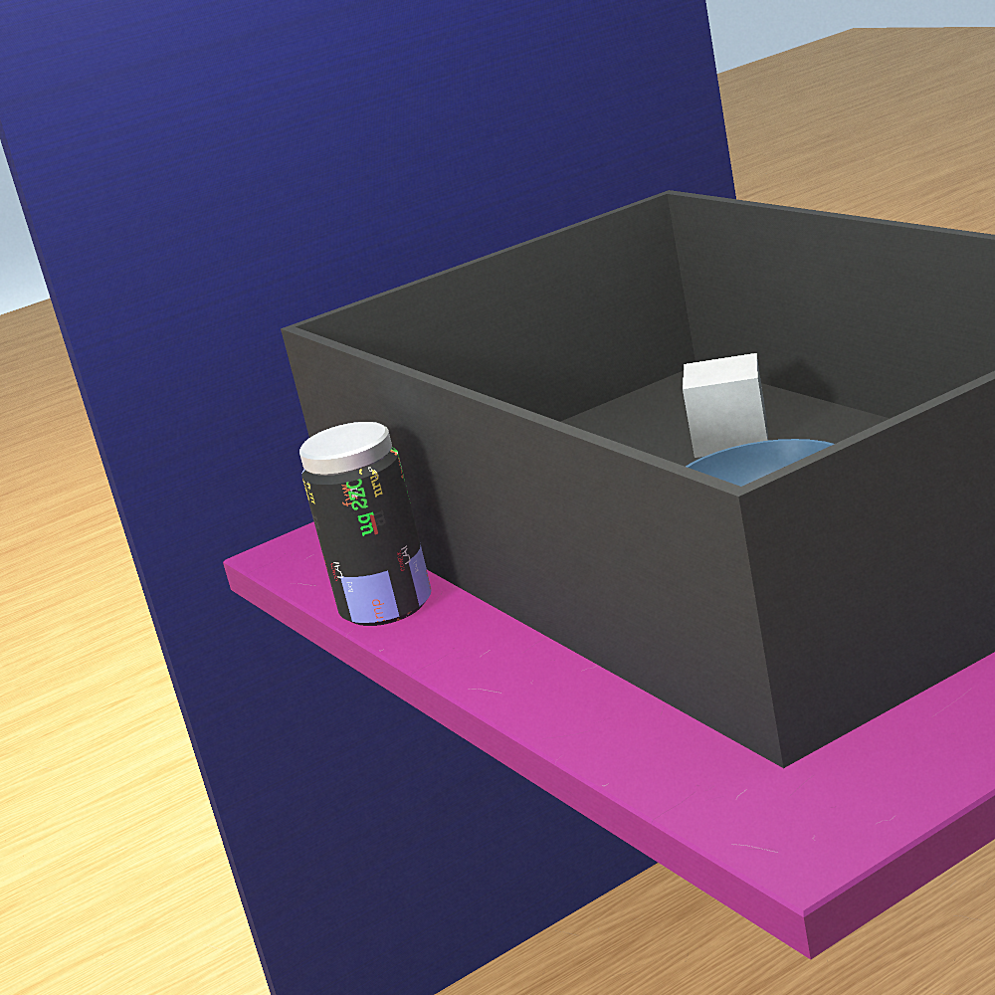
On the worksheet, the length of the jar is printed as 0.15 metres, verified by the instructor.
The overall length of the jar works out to 0.15 metres.
